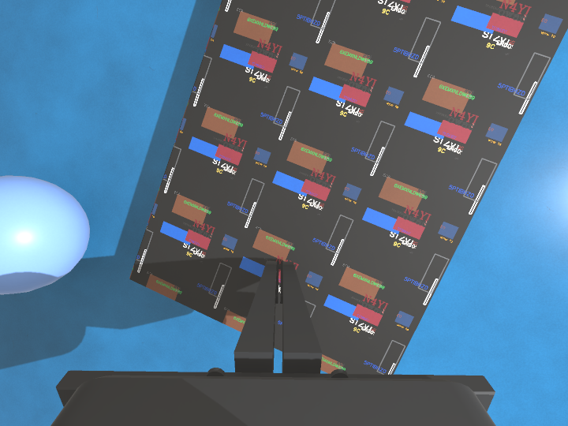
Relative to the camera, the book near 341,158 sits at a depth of 5.7 inches.
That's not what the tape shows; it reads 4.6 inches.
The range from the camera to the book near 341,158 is 4.6 inches.
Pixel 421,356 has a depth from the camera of 5.3 inches.
